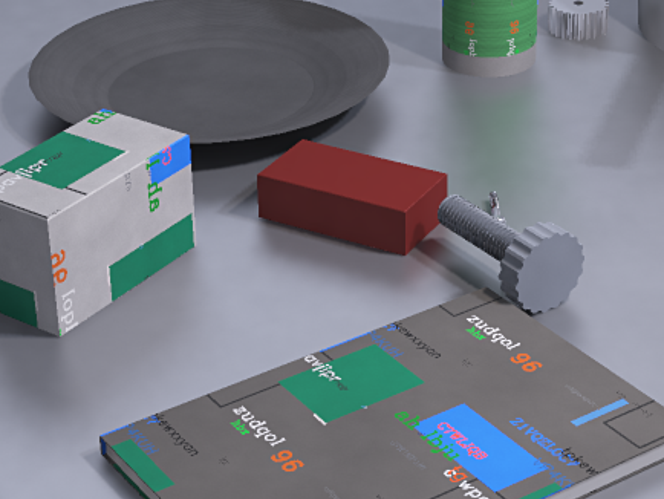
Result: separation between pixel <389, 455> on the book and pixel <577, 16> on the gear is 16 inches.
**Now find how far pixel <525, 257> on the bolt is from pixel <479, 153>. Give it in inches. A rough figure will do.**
I get 6 inches.

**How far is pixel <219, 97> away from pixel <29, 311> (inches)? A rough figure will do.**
I get 9 inches.

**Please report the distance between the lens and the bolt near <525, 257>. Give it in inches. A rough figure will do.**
Depth: 30 inches.

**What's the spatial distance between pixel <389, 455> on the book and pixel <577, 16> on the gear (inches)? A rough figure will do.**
Straight line: 16 inches.

